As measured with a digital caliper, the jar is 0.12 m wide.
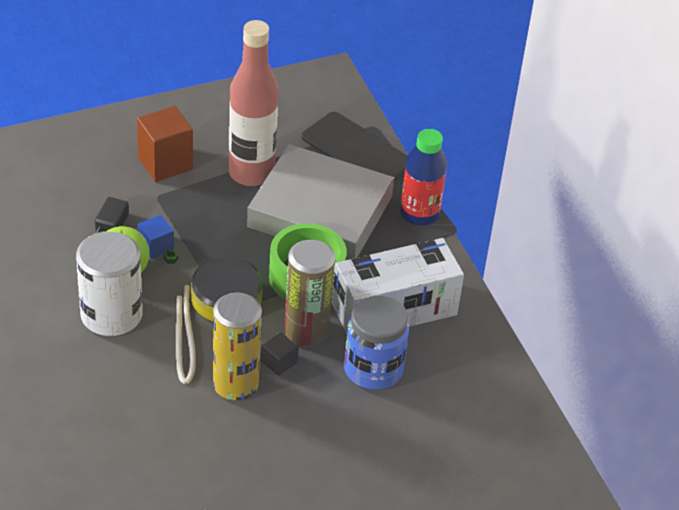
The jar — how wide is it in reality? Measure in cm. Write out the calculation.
Physical span ≈ 12.0 cm (from the question)
Answer: 12.0 cm
